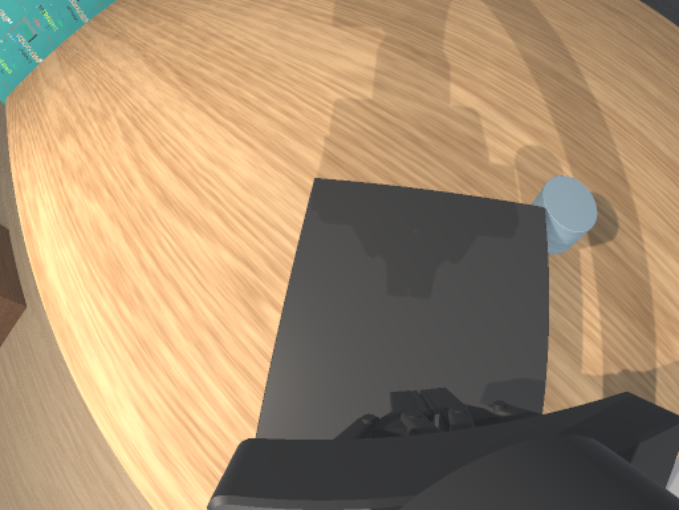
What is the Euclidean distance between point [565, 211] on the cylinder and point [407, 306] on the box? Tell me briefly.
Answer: 13.4 cm or so.
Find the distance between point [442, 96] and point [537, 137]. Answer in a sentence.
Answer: The distance is about 10.2 cm.
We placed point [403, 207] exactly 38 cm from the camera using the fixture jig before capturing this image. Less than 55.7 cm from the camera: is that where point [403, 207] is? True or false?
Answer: True.
